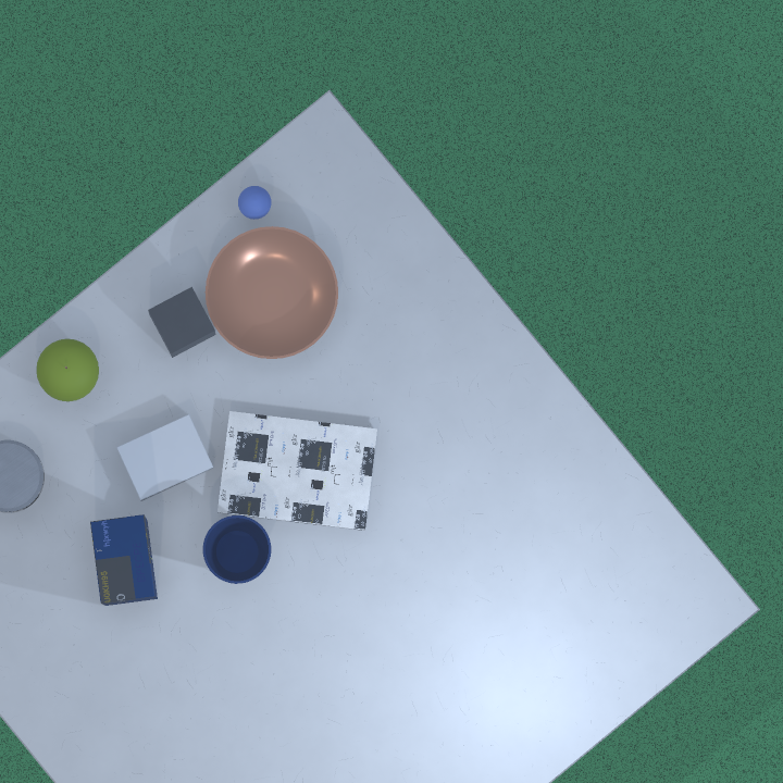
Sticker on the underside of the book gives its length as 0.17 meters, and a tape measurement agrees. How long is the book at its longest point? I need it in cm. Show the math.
Real span = 17.0 cm (from the question)
There's nothing to calculate: the length is 17.0 cm.
